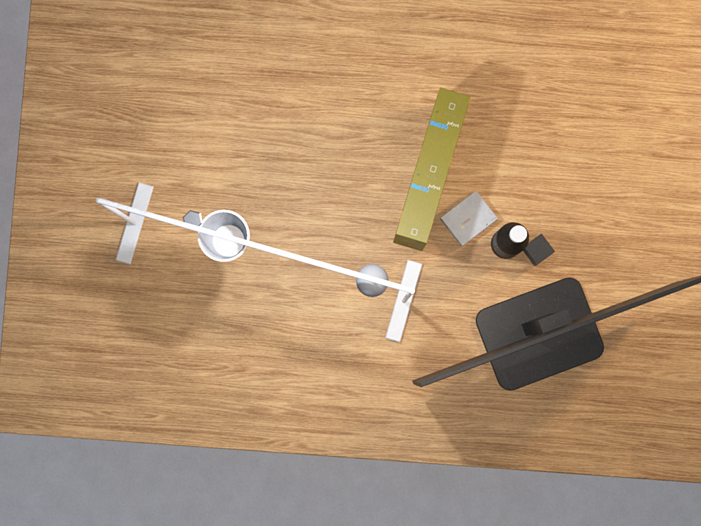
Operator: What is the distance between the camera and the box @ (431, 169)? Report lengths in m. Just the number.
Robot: 2.76
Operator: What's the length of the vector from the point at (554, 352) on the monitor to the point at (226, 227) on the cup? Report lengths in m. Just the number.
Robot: 0.71
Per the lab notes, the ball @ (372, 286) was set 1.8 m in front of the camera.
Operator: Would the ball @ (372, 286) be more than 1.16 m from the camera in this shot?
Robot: Yes.
